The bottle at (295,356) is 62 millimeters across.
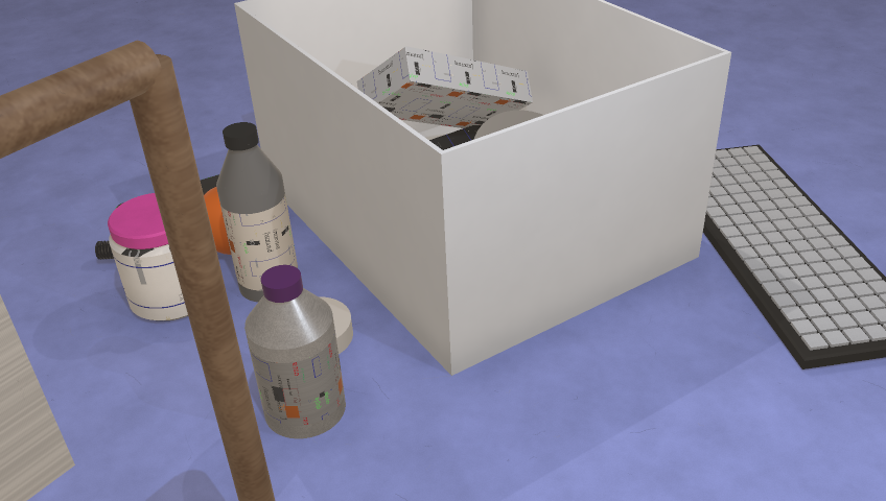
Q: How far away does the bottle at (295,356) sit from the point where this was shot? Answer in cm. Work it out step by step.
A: True size ≈ 6.2 cm (from the question)
Endpoints: (252, 360), (337, 343)
Size in pixels = √((337 − 252)² + (360 − 343)²) = 87 px
Focal length ≈ 870 px
Distance = focal length × true size ÷ size in pixels = 870 × 6.2 ÷ 87 = 62.0 cm
